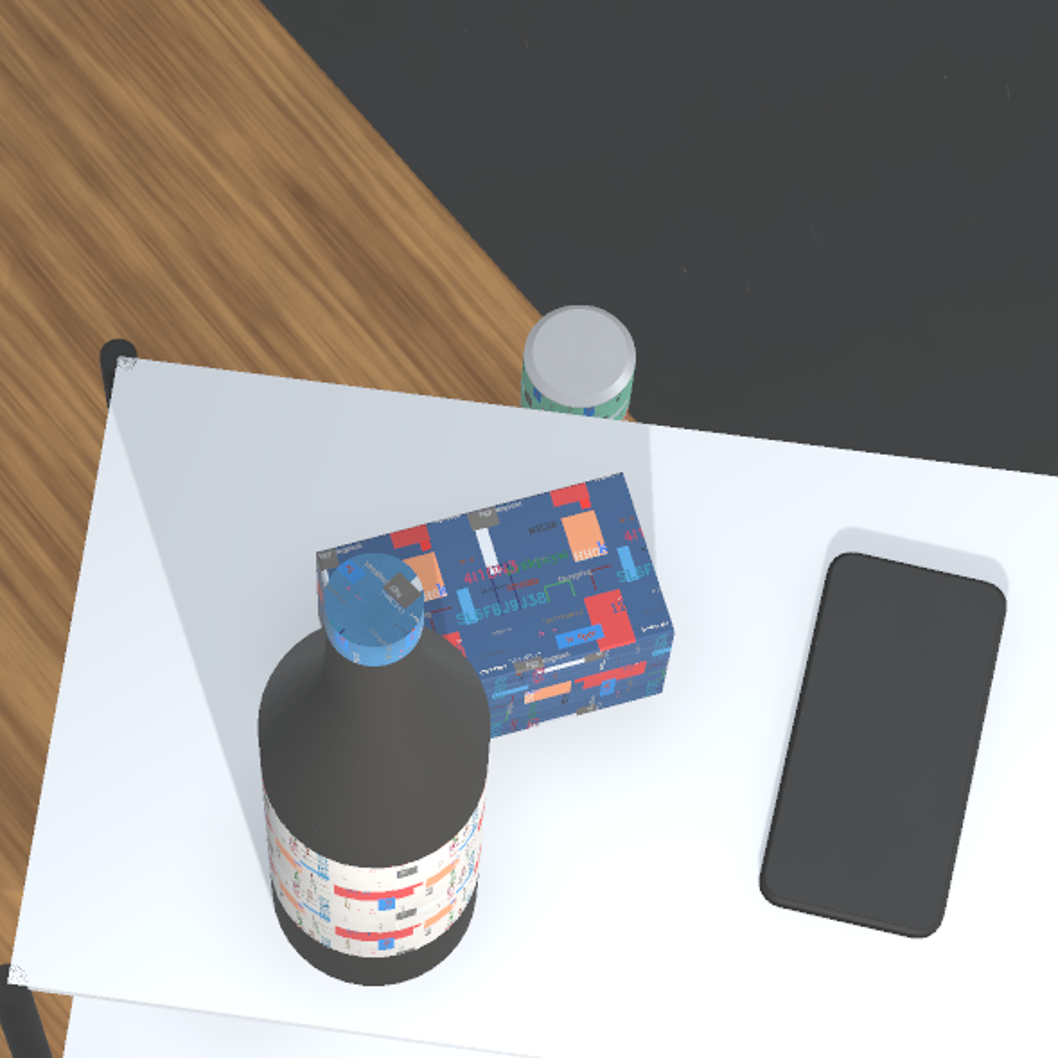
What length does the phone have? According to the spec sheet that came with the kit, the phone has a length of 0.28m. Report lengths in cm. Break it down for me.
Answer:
True size ≈ 28.0 cm (given)
So the length is 28.0 cm.
